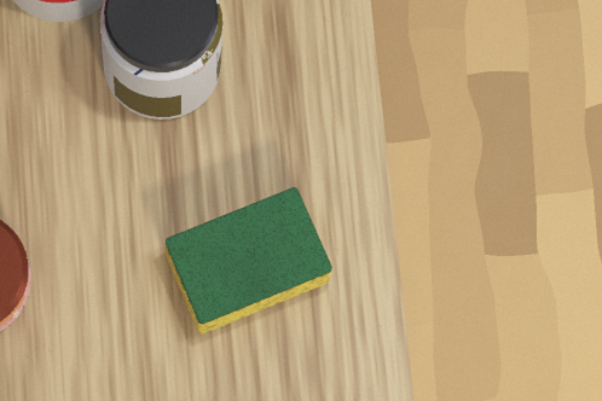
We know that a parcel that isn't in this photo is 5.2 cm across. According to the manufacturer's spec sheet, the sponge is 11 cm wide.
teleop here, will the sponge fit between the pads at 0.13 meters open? Yes
